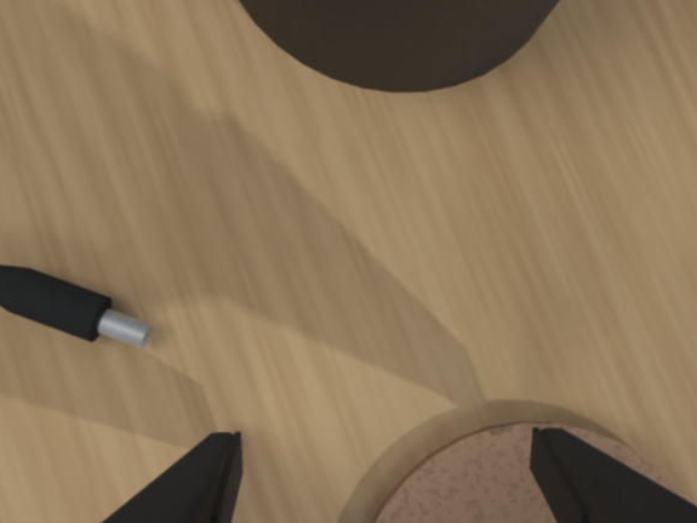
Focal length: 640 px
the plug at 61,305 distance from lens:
130 mm.
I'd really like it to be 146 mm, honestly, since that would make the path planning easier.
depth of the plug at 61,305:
130 mm.
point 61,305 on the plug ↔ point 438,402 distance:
83 mm.
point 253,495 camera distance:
137 mm.
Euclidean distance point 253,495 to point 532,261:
83 mm.
